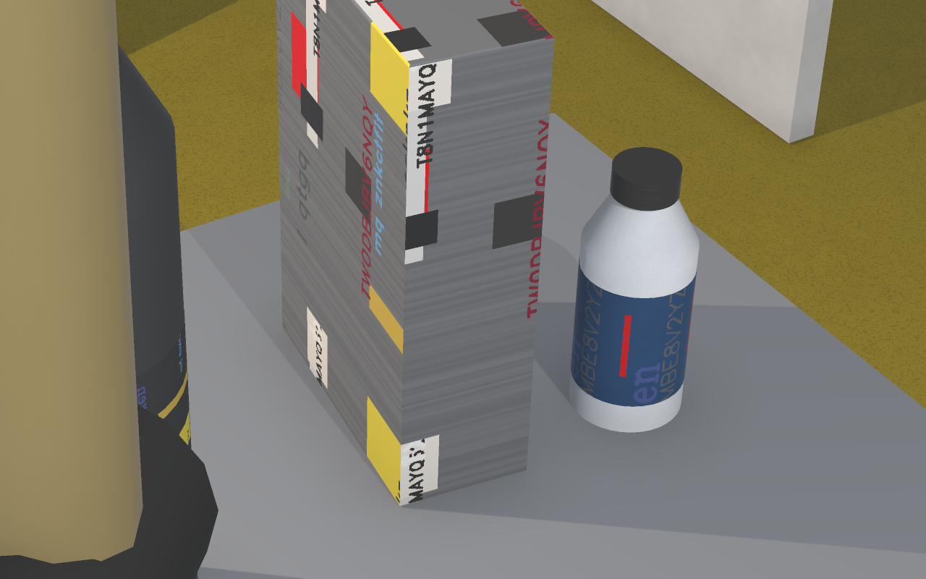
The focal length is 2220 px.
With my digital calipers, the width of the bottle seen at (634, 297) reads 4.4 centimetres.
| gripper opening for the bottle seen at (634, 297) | 4.4 centimetres |
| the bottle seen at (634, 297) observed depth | 83 centimetres |
